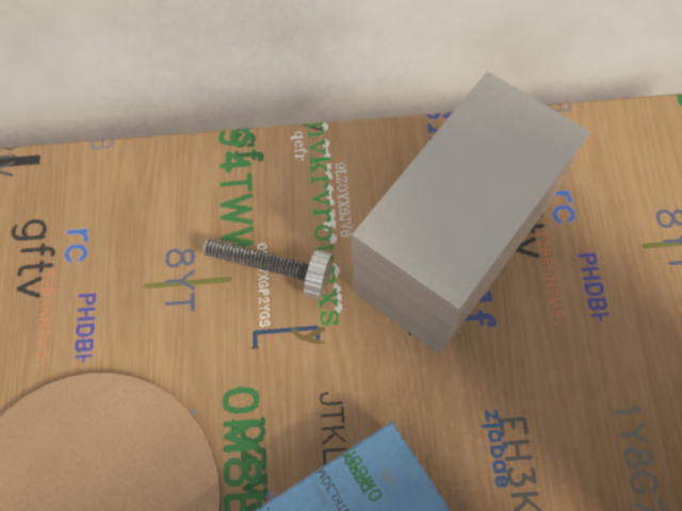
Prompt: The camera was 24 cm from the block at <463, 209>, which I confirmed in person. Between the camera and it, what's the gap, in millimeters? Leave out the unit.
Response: 240

